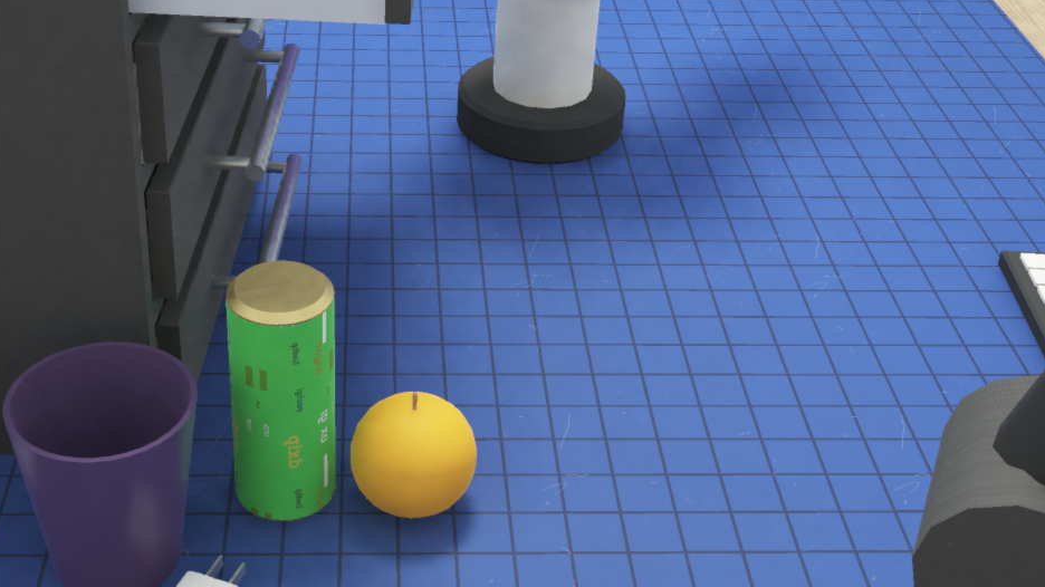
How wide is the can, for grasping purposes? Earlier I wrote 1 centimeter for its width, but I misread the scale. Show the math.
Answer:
Depth ≈ 75.2 cm
Edges: (231, 391), (333, 390)
Size in the image = √((333 − 231)² + (391 − 390)²) = 102 px
Focal length ≈ 1510 px
True size = depth × size in the image ÷ focal length = 75.2 × 102 ÷ 1510 = 5.1 cm
